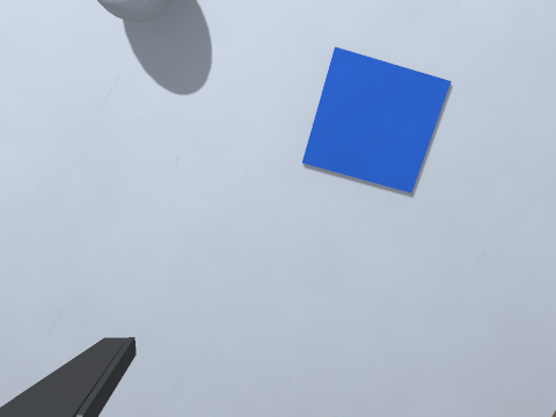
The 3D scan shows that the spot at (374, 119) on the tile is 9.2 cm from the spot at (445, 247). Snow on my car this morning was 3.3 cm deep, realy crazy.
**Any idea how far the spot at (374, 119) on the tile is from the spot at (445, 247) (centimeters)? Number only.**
9.2

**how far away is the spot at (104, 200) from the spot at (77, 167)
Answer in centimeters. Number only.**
2.5

